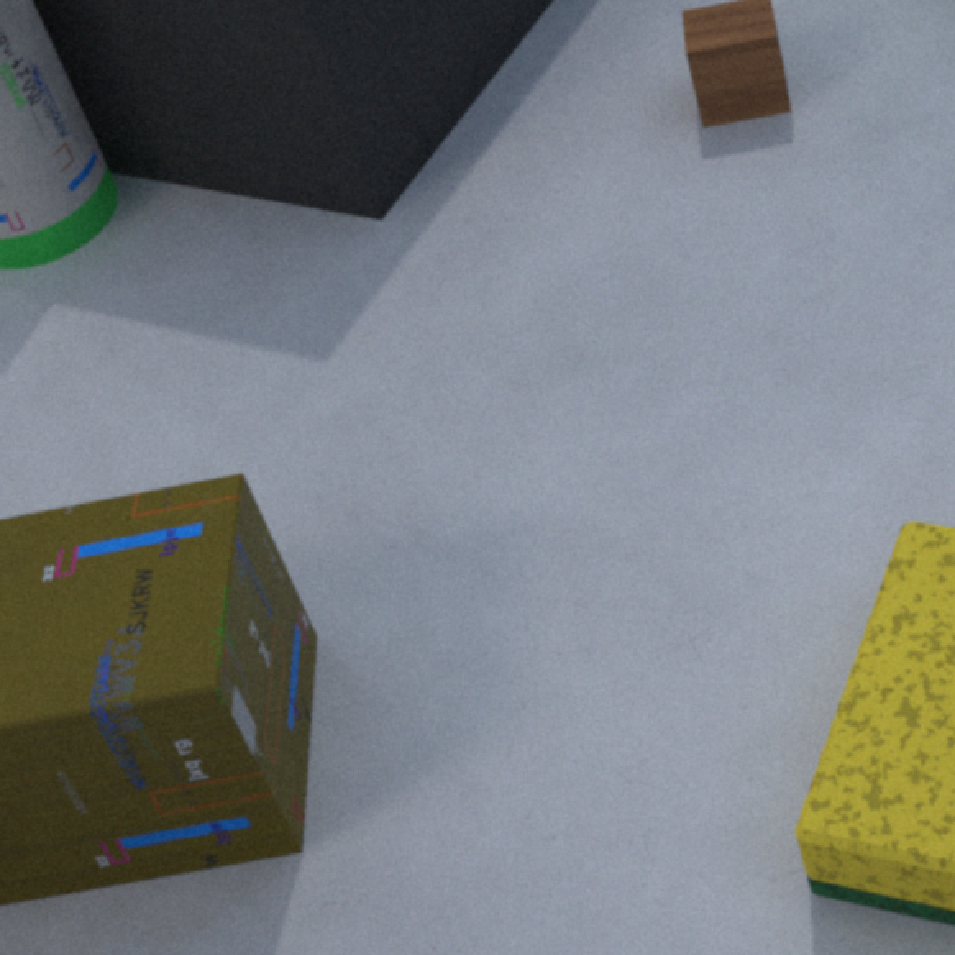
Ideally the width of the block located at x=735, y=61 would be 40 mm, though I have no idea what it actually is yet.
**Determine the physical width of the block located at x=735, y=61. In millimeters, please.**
32 mm

